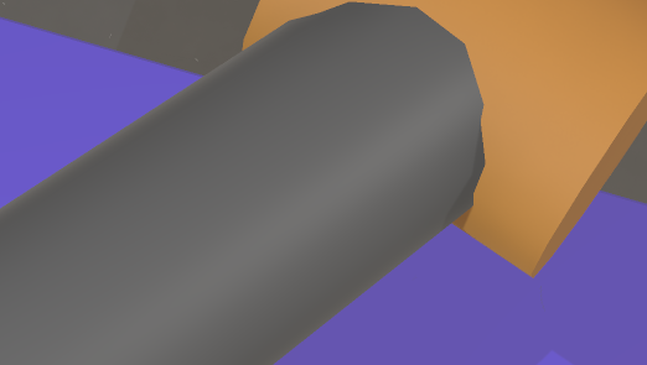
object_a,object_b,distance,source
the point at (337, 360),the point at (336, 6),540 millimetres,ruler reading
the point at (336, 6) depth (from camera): 525 millimetres
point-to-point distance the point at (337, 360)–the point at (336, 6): 540 millimetres
